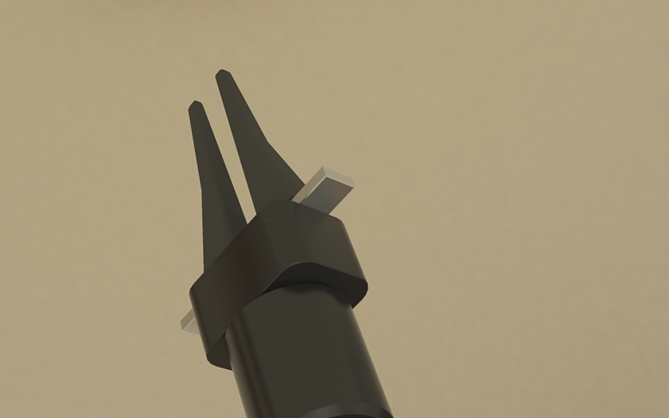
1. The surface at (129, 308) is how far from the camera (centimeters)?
approximately 159.7 centimeters
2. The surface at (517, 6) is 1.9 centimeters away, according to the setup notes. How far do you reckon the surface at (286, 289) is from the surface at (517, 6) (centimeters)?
approximately 151.7 centimeters
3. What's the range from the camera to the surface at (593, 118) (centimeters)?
approximately 188.6 centimeters
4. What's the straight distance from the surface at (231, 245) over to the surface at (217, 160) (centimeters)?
approximately 7.7 centimeters
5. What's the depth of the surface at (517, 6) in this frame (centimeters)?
1.9 centimeters can't be right. It looks like about 198.8 centimeters.
